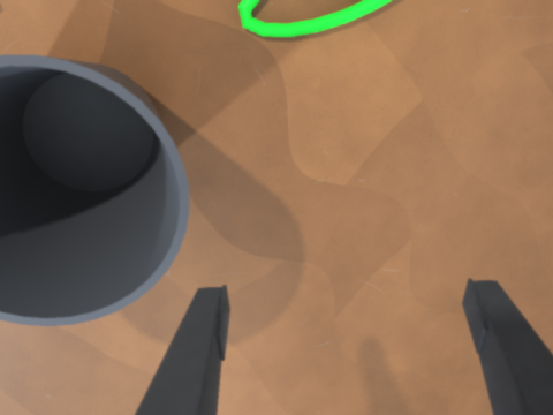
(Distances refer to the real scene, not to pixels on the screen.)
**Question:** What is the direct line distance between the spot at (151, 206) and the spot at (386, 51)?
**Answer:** Looks like 129 mm.

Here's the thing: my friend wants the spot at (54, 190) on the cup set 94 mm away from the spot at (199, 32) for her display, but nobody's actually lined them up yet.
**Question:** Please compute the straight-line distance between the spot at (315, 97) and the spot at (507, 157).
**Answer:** roughly 110 mm

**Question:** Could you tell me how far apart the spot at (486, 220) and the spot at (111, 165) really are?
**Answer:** Roughly 196 mm in a straight line.

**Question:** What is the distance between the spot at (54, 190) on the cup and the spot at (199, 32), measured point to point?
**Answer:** They're about 93 mm apart.

